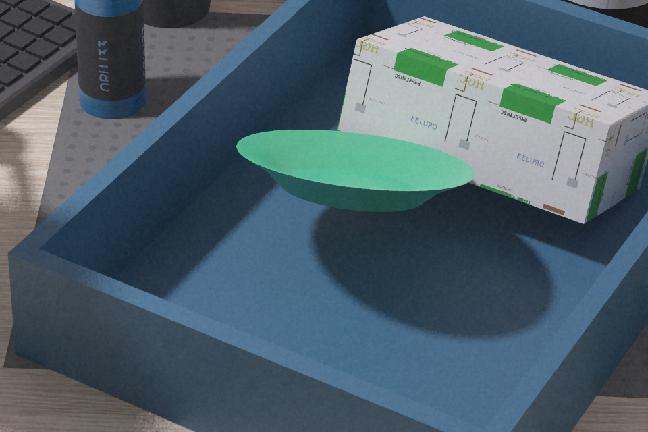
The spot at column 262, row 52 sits 139 cm from the camera.
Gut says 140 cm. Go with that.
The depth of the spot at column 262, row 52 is 139 cm.
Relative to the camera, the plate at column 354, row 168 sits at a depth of 134 cm.
